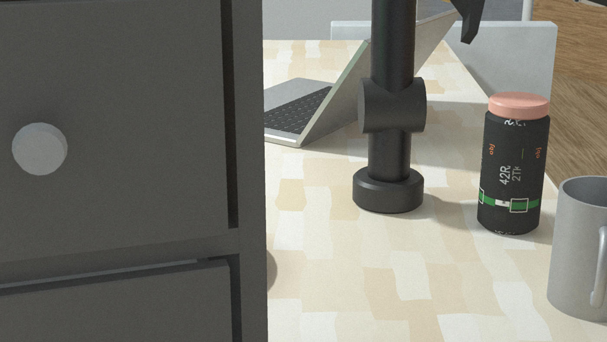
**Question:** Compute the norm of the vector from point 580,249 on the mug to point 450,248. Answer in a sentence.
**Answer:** The distance from point 580,249 on the mug to point 450,248 is 183 mm.

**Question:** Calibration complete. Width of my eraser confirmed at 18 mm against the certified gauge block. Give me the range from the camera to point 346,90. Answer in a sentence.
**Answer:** Along the camera's viewing axis, point 346,90 is 1180 mm out.

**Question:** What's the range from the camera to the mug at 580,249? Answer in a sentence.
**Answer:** The mug at 580,249 is at a depth of 743 mm.

